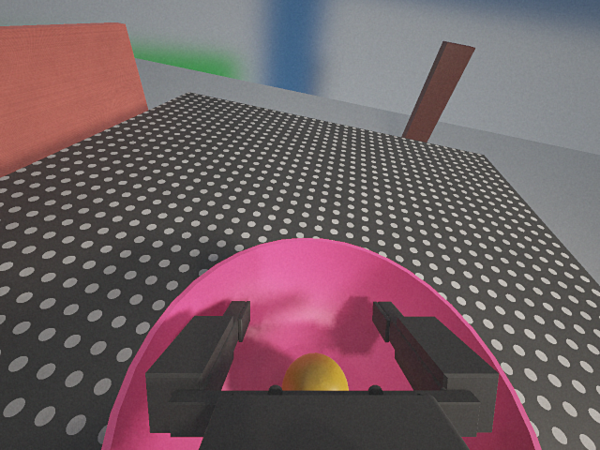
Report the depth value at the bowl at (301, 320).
The camera is 19.1 centimeters from the bowl at (301, 320).

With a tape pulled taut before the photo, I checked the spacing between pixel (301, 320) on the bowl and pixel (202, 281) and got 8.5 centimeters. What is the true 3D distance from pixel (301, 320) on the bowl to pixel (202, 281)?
It's 8.5 centimeters, as stated.

